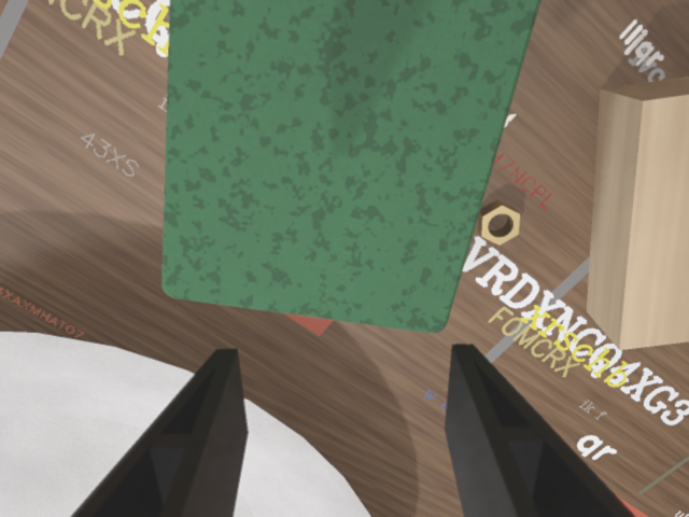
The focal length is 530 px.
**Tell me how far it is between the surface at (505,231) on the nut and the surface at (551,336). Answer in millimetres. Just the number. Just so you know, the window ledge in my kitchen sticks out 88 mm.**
40

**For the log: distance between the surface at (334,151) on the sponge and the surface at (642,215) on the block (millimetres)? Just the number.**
72

